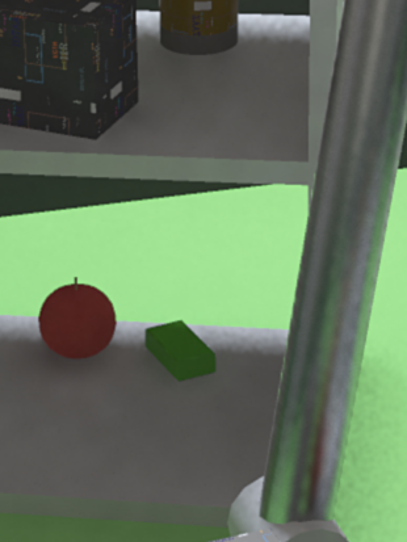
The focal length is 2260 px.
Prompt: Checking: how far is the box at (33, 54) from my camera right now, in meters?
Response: The depth is 1.47 m.

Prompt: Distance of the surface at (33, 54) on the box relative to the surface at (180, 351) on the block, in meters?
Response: I get 0.35 m.

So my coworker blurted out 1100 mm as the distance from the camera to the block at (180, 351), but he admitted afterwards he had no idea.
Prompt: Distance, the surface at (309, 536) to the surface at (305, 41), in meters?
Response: Around 0.43 m.

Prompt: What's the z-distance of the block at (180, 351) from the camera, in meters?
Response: That's 1.74 m.

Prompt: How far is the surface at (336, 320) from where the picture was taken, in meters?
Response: I'd estimate 1.31 m.

